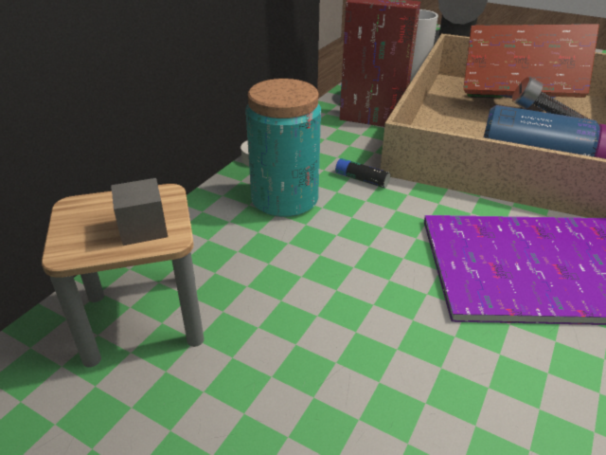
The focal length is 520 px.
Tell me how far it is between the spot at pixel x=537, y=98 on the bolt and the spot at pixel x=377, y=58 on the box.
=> About 22.4 cm.
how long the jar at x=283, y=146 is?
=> About 15.5 cm.
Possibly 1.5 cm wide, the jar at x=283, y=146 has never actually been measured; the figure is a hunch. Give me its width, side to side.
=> About 7.9 cm.
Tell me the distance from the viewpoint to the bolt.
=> About 68 cm.
